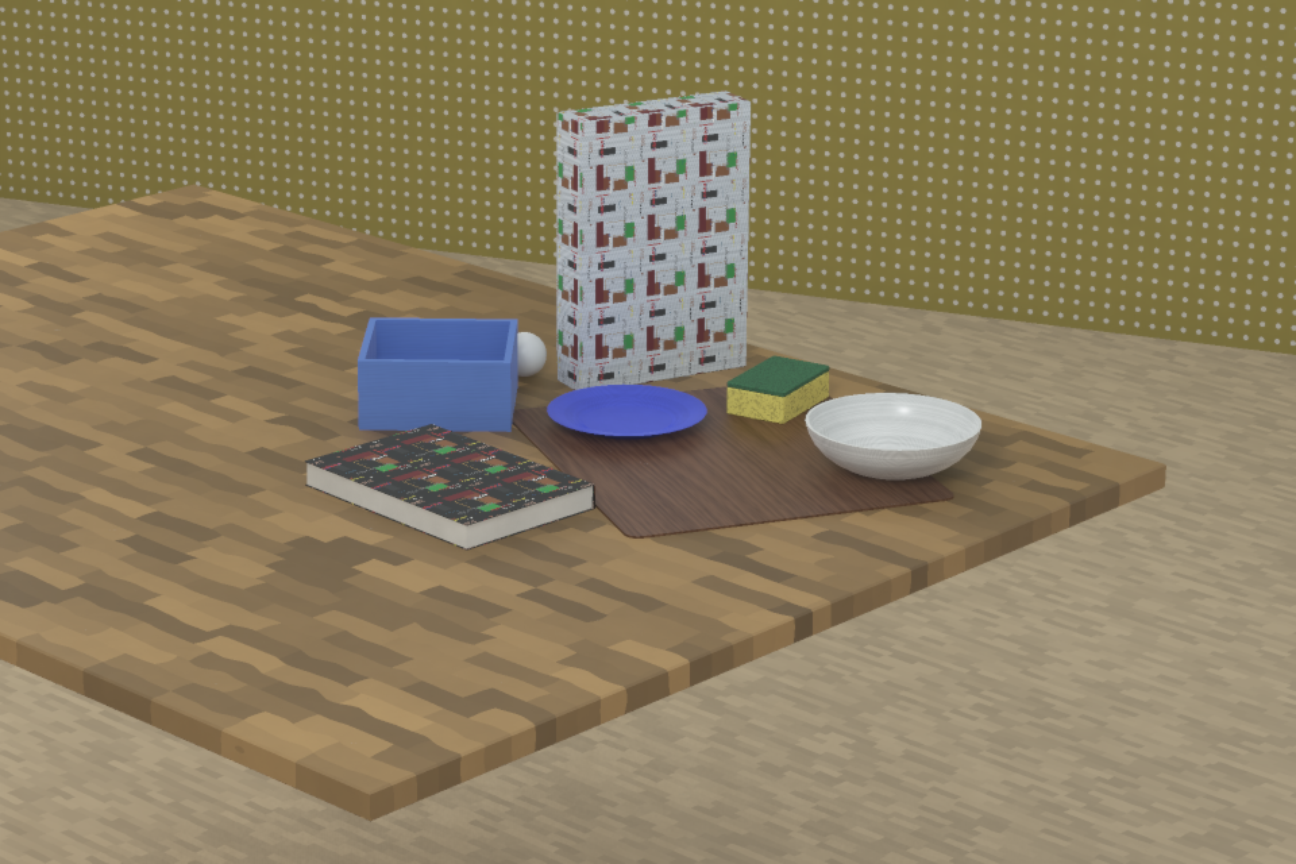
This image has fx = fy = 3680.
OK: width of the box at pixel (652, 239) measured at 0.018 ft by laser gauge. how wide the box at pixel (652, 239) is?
I think there's been a mix-up: it looks like 0.7 ft, not 0.018 ft.

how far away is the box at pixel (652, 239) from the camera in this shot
13.2 ft.

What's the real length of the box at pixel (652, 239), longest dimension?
1 ft.

